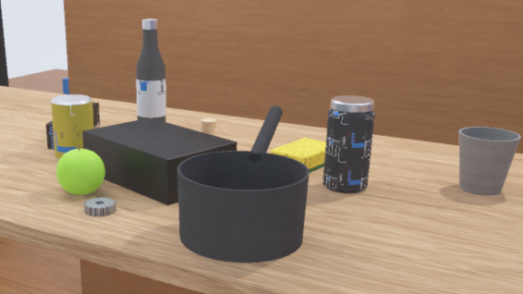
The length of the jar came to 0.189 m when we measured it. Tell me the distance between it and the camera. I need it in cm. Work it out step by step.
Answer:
Physical size ~ 18.9 cm (given)
Edge pixels: (343, 192), (353, 95)
Apparent size = sqrt((353 - 343)**2 + (192 - 95)**2) = 98 px
Focal length ~ 660 px
Depth = focal length * physical size / apparent size = 660 * 18.9 / 98 = 127.3 cm
